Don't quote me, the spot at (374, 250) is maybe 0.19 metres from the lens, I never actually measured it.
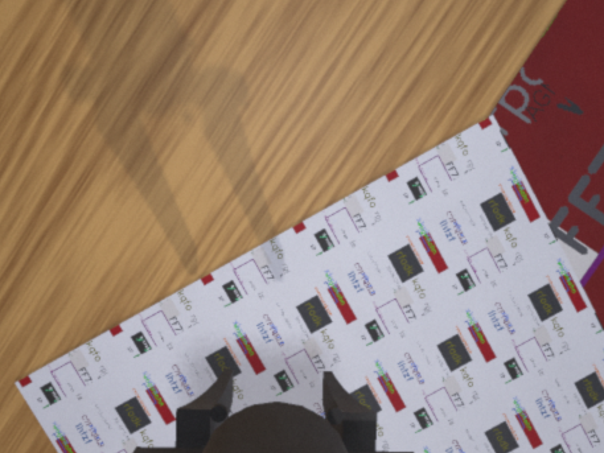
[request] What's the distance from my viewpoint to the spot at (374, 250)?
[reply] 0.2 metres
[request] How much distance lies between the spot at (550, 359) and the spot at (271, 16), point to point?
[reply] 0.241 metres
